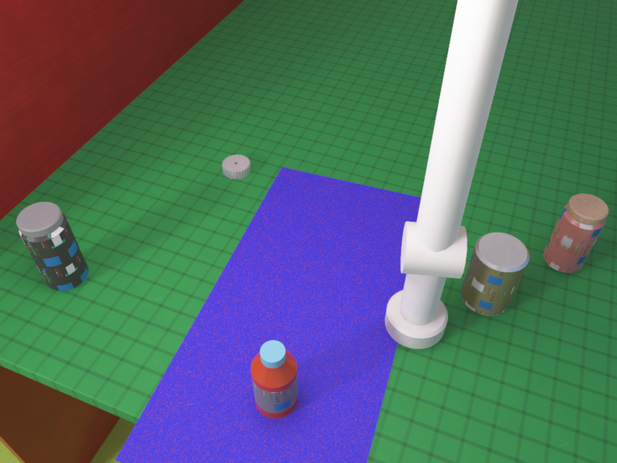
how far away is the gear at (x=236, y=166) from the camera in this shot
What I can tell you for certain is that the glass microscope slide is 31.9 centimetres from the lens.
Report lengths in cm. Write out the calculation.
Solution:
True size: about 5.2 cm
Edges: (222, 169), (250, 165)
Size in pixels = sqrt((250 - 222)^2 + (169 - 165)^2) = 28 px
Focal length: about 560 px
Distance = focal length * true size / size in pixels = 560 * 5.2 / 28 = 104.0 cm
